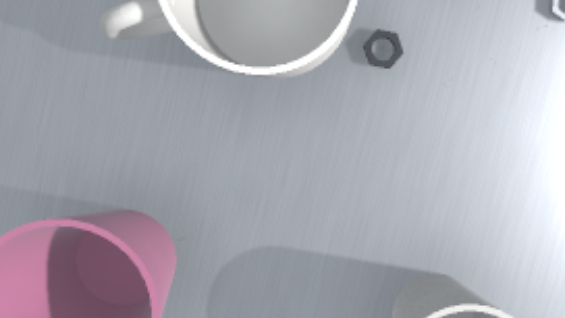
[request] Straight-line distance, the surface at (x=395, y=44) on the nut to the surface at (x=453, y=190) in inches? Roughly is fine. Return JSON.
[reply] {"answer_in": 4}
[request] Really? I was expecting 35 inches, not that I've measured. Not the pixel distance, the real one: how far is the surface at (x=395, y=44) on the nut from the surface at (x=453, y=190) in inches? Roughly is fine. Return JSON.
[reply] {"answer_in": 4}
